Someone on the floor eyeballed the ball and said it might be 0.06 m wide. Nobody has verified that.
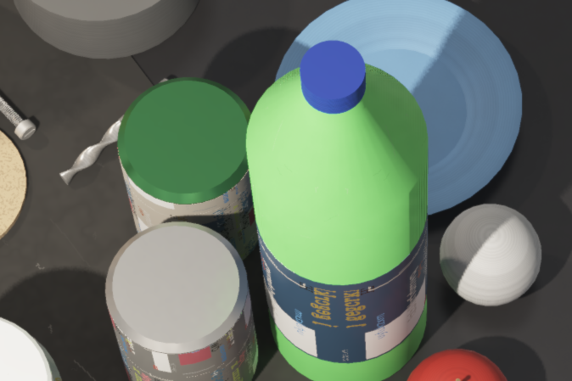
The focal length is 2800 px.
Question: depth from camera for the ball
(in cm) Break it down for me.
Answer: Actual size ≈ 5.6 cm
Edge pixels: (440, 254), (541, 254)
Size in the image = 541 − 440 = 101 px
Distance from the camera = focal length × actual size / size in the image = 2800 × 5.6 / 101 = 155.2 cm
